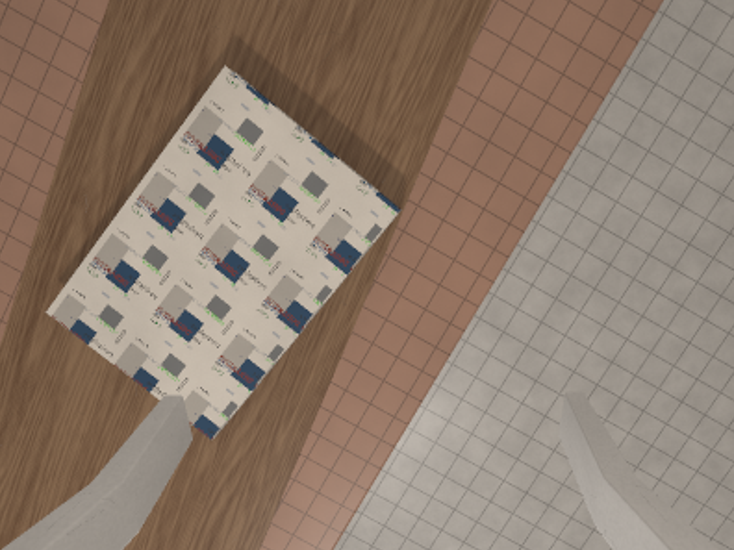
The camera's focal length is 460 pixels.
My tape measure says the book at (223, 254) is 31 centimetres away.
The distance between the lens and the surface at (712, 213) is 82.4 centimetres.
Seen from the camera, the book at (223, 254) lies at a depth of 31 centimetres.
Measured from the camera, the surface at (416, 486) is 101 centimetres away.
